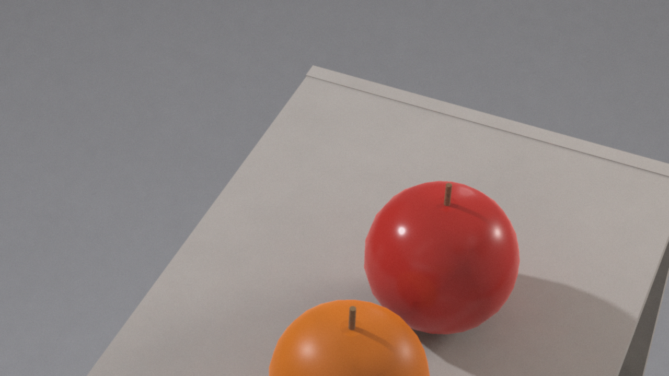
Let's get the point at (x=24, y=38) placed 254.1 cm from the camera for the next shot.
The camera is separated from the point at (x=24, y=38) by 276.9 cm.
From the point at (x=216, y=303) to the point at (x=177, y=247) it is 174 cm.
